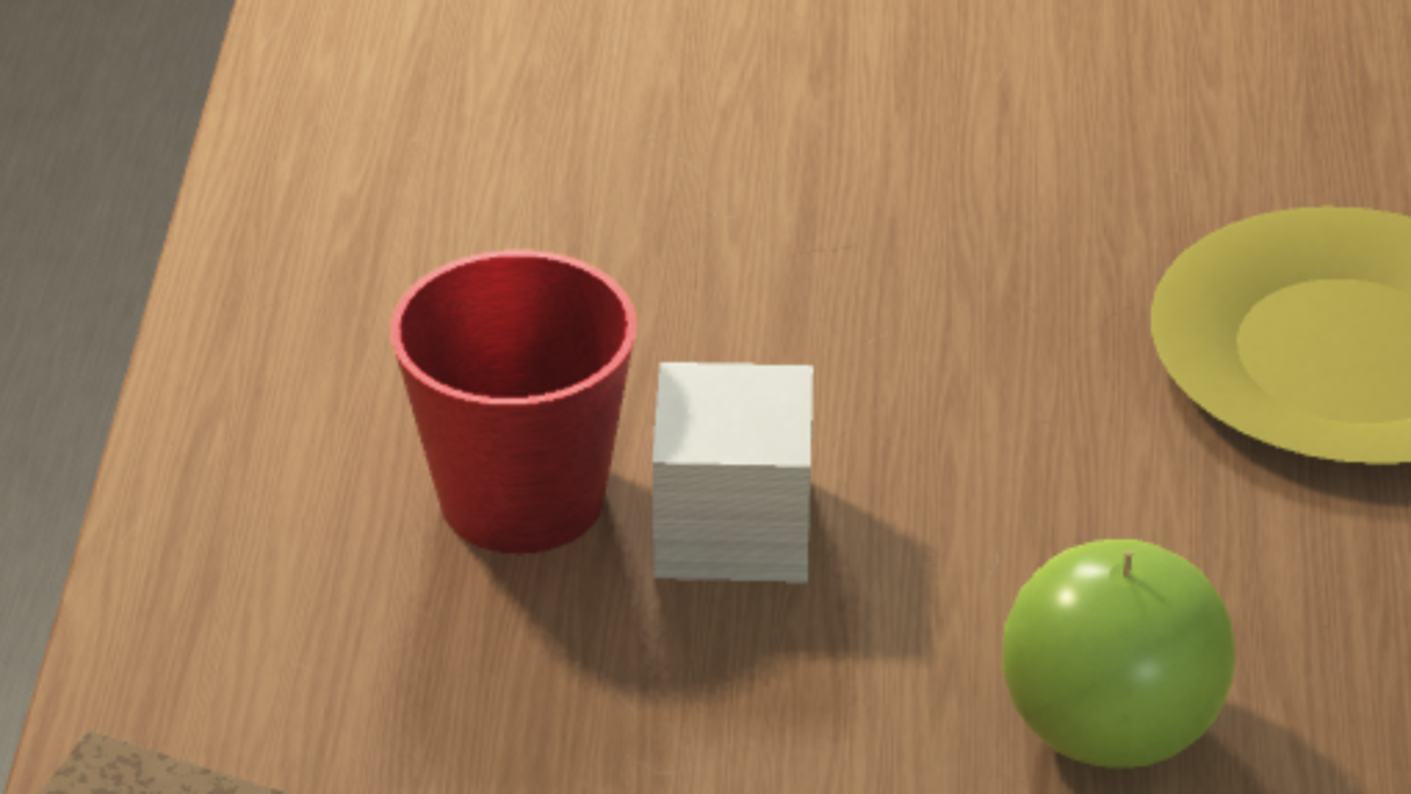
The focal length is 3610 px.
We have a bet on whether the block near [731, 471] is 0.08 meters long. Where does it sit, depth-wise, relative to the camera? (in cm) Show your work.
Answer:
Actual size ~ 7.9 cm
Edge pixels: (729, 580), (734, 367)
Size in the image = sqrt((734 - 729)**2 + (580 - 367)**2) = 213 px
Depth = focal length * actual size / size in the image = 3610 * 7.9 / 213 = 133.9 cm
